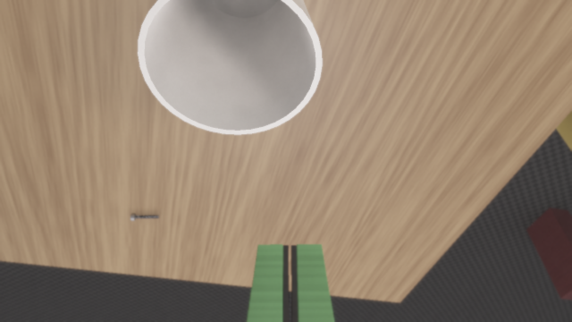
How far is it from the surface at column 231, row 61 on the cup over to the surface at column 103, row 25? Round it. About 4 in.
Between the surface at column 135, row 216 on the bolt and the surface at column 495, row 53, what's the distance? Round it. About 15 in.
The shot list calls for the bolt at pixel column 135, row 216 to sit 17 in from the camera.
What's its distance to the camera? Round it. About 18 in.
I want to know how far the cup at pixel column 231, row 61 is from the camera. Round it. About 11 in.
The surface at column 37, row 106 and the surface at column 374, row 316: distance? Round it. About 74 in.
